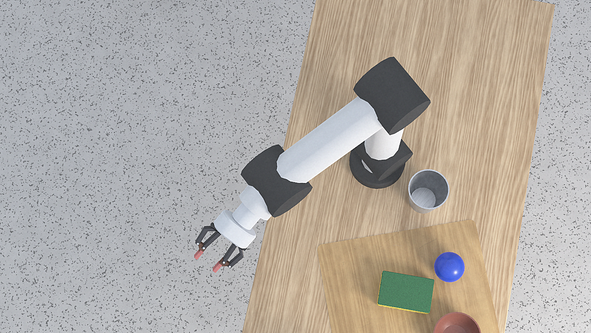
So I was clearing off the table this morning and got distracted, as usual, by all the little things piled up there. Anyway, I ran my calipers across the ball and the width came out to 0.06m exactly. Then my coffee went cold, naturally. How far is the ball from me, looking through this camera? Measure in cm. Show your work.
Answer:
Actual size = 6.0 cm (from the question)
Opposite edges: (438, 256), (459, 277)
Size in the image = √((459 − 438)² + (277 − 256)²) = 30 px
Focal length ≈ 970 px
Depth = focal length × actual size ÷ size in the image = 970 × 6.0 ÷ 30 = 194.0 cm
